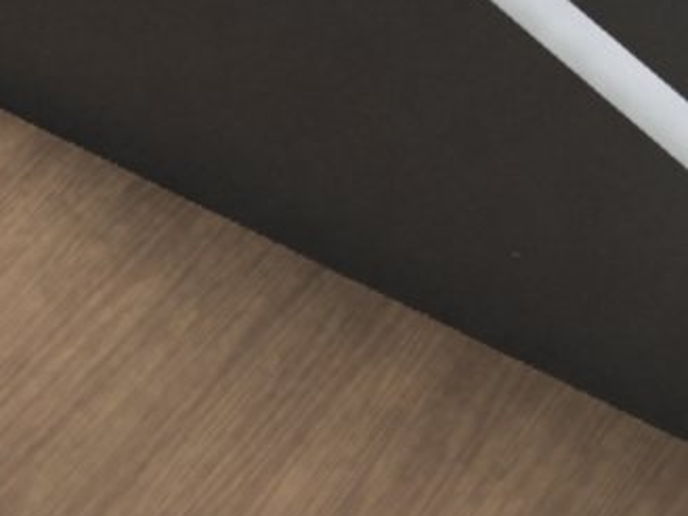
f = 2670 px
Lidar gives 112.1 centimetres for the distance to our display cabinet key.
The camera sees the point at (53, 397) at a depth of 99.2 centimetres.
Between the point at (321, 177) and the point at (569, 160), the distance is 12 centimetres.
